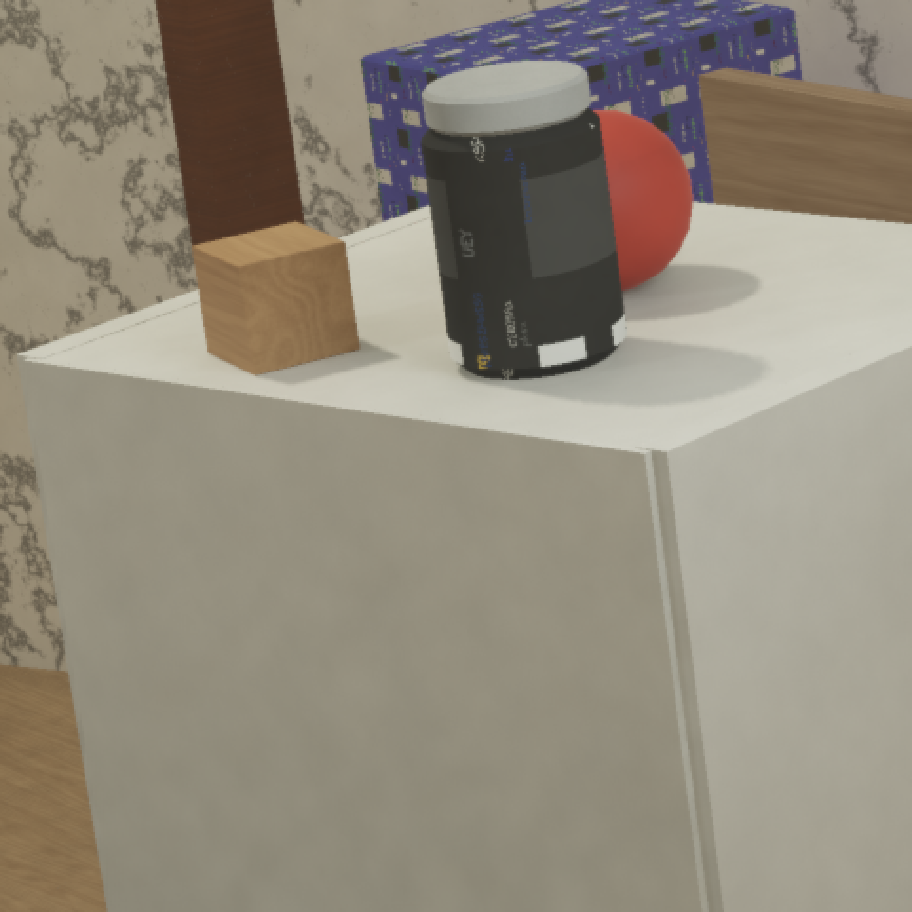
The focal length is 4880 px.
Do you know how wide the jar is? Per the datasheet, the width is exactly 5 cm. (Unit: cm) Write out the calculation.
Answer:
Actual size ≈ 5.0 cm (from the question)
There's nothing to calculate: the width is 5.0 cm.
